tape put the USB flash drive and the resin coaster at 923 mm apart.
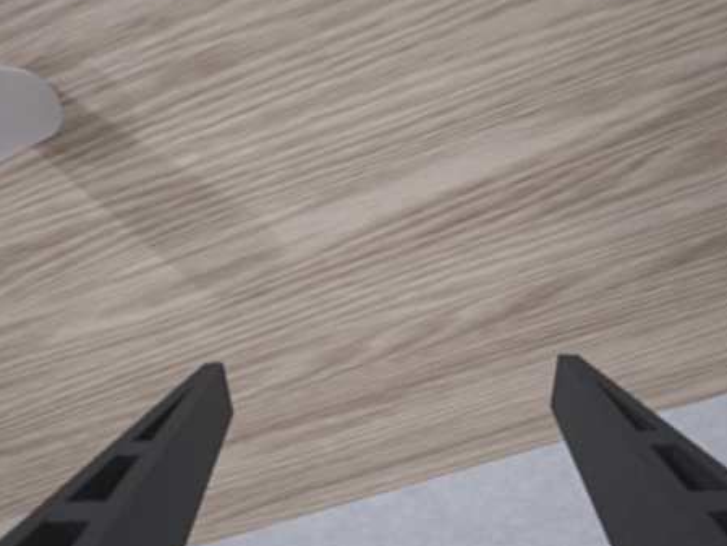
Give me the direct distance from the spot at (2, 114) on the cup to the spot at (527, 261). 376 mm.
